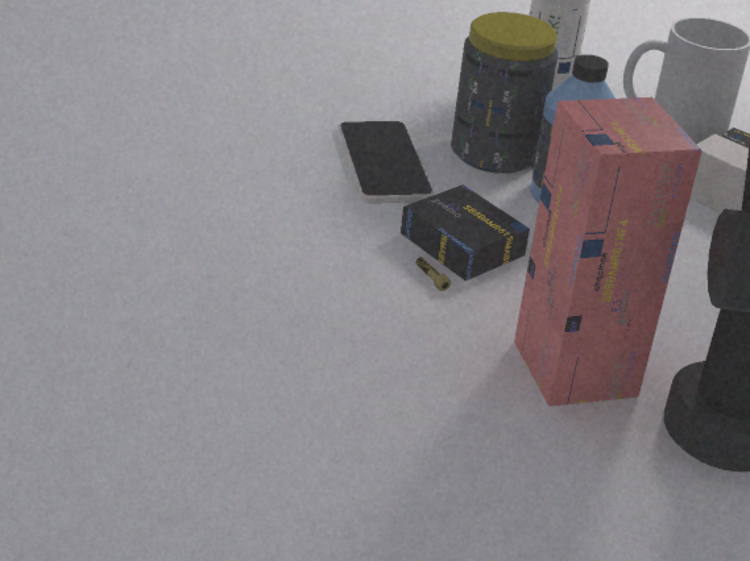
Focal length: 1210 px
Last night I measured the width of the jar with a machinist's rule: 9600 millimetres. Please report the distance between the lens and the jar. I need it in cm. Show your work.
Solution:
9600 millimetres can't be right, so I'll go by the picture.
Physical size ~ 8.1 cm
Opposite edges: (459, 86), (545, 98)
Size in pixels = sqrt((545 - 459)**2 + (98 - 86)**2) = 87 px
Depth = focal length * physical size / size in pixels = 1210 * 8.1 / 87 = 112.7 cm
